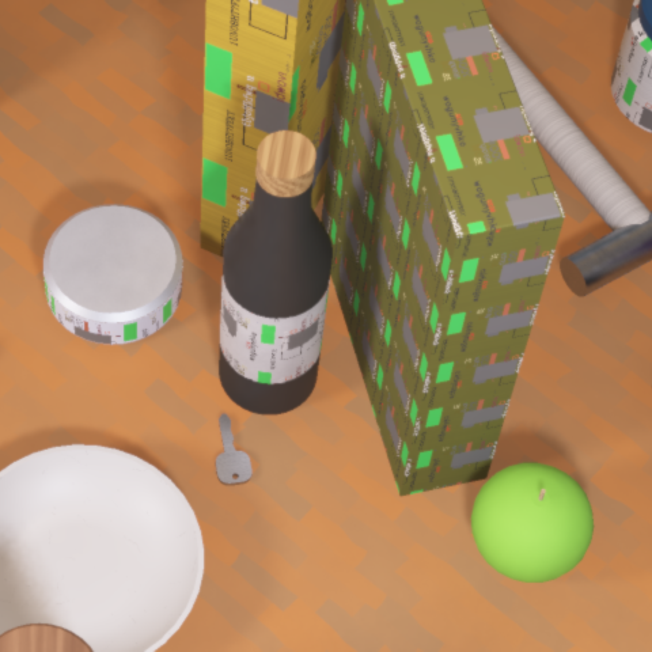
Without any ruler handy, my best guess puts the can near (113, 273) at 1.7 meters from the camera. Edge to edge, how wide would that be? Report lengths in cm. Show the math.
Depth ≈ 128.1 cm
Edges: (44, 274), (181, 274)
Size in the image = 181 - 44 = 137 px
Focal length ≈ 2110 px
Physical size = depth · size in the image / focal length = 128.1 · 137 / 2110 = 8.3 cm
